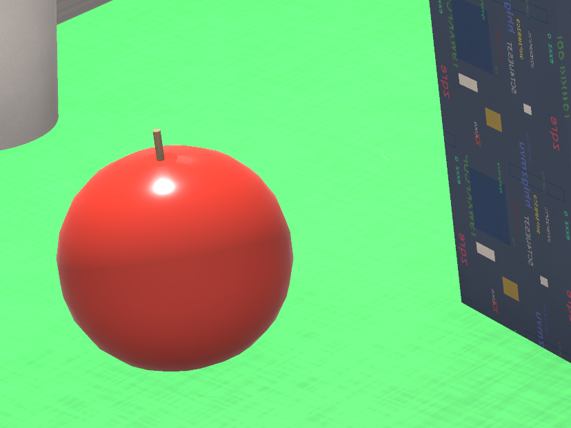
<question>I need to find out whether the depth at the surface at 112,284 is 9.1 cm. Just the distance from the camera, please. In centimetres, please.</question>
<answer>114.8 centimetres.</answer>
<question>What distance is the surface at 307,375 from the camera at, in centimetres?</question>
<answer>117.1 centimetres.</answer>
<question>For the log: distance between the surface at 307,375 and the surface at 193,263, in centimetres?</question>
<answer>5.8 centimetres.</answer>
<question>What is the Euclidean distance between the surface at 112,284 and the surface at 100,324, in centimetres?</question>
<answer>1.7 centimetres.</answer>
